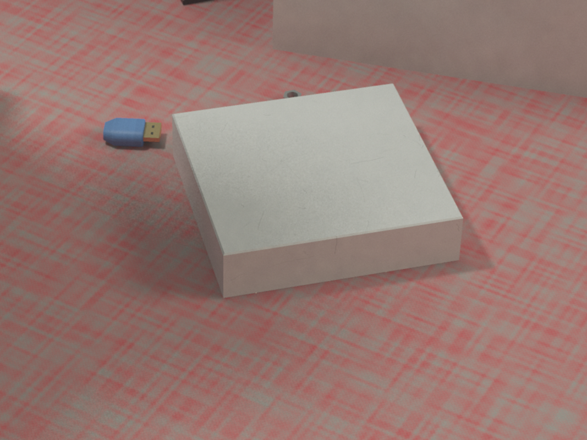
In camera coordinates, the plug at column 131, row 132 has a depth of 1.06 m.
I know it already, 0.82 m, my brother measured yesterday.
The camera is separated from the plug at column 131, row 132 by 0.82 m.
